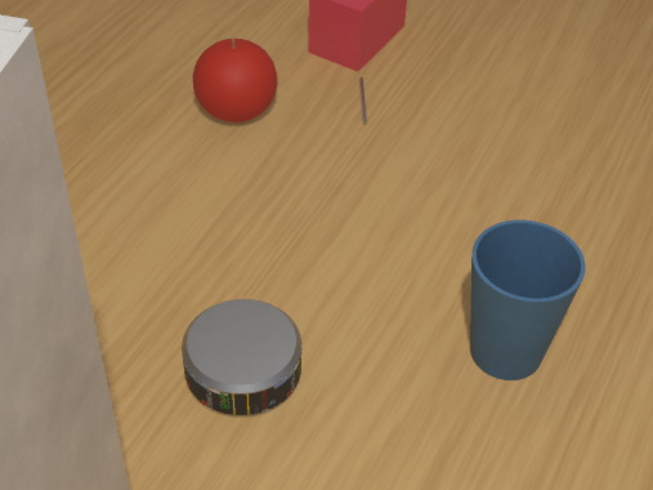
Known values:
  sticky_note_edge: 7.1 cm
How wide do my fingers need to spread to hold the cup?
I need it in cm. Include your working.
Distance from the camera ~ 69.7 cm
Endpoints: (472, 276), (560, 321)
Apparent size = sqrt((560 - 472)**2 + (321 - 276)**2) = 99 px
Focal length ~ 1040 px
Real size = distance from the camera * apparent size / focal length = 69.7 * 99 / 1040 = 6.6 cm
